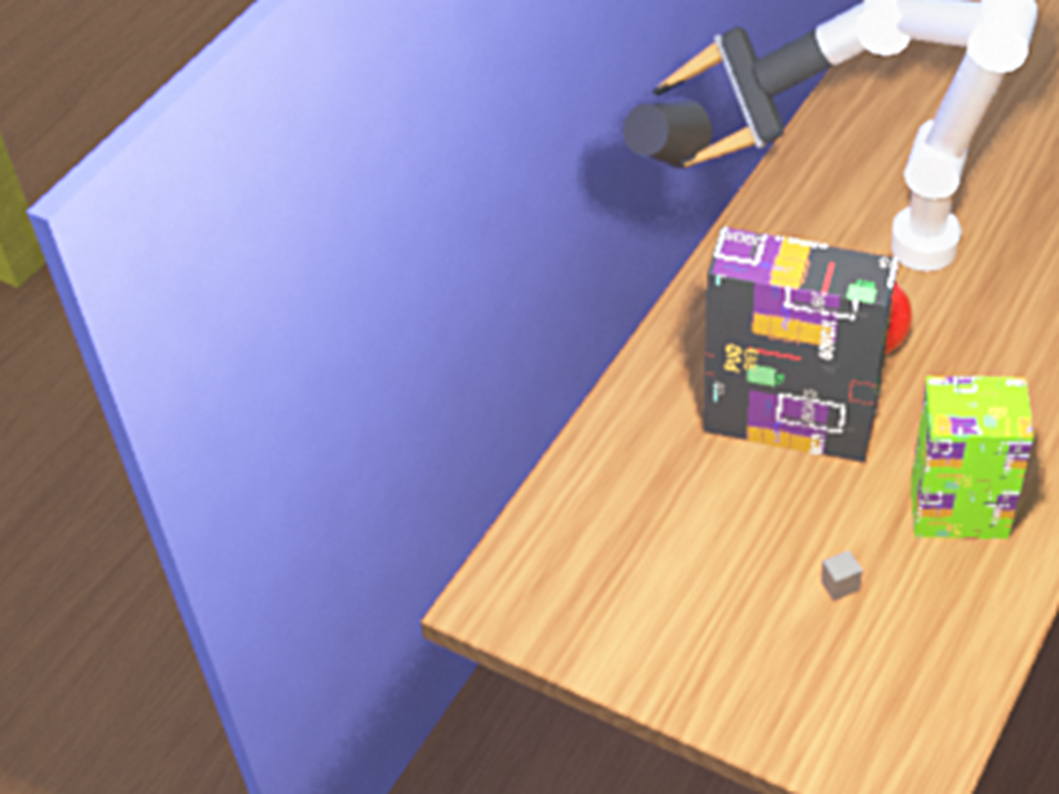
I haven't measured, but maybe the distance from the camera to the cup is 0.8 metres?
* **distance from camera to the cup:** 1.8 metres
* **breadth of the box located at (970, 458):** 0.1 metres
